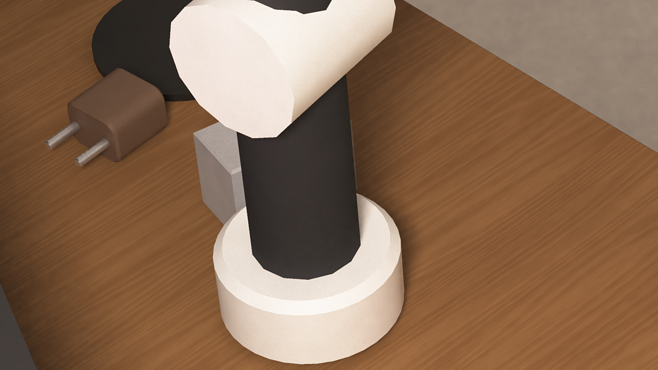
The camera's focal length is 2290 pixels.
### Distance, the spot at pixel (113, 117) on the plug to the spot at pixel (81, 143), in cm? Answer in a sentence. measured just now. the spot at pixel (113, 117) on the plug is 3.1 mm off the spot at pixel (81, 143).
Roughly 3.1 cm. The 3.1 mm figure must have the wrong number or unit.

